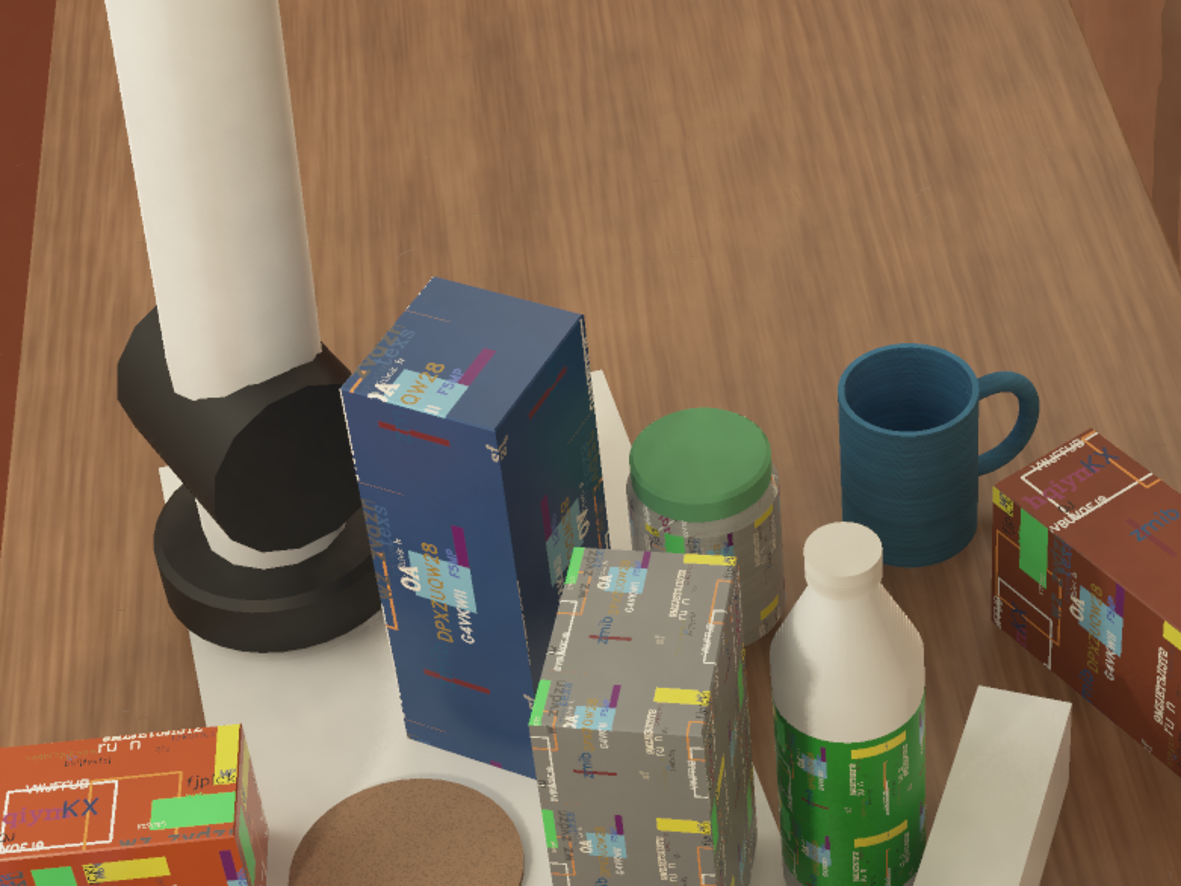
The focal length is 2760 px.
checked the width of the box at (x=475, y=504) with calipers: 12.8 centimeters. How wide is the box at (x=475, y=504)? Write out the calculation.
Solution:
Real size = 12.8 cm (as stated)
There's nothing to calculate: the width is 12.8 cm.
